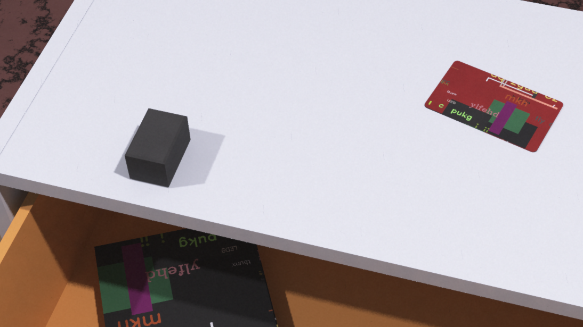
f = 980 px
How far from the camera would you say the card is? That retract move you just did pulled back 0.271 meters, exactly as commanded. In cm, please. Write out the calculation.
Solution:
Actual size ≈ 8.6 cm
Opposite edges: (439, 82), (549, 128)
Size in the image = sqrt((549 - 439)^2 + (128 - 82)^2) = 119 px
Depth = focal length * actual size / size in the image = 980 * 8.6 / 119 = 70.8 cm
